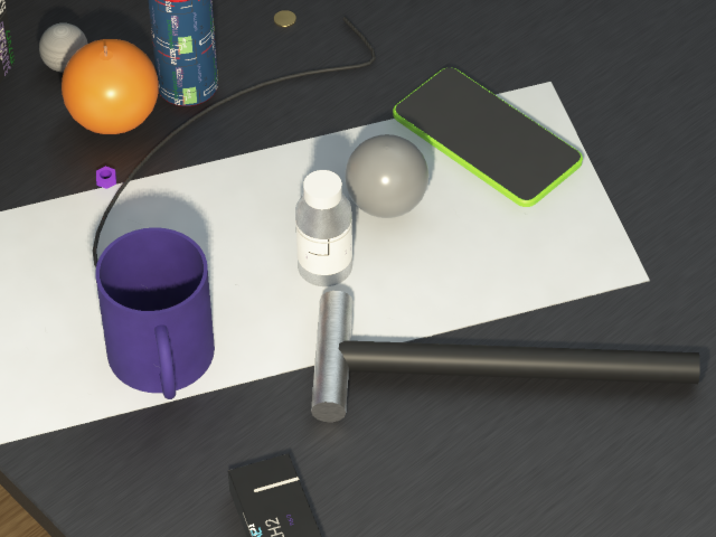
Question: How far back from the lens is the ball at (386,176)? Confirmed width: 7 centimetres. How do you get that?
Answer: Real span: about 7.0 cm, as given
Opposite edges: (345, 176), (427, 176)
Span in the image = 427 - 345 = 82 px
Focal length: about 2510 px
Distance = focal length * real span / span in the image = 2510 * 7.0 / 82 = 214.3 cm
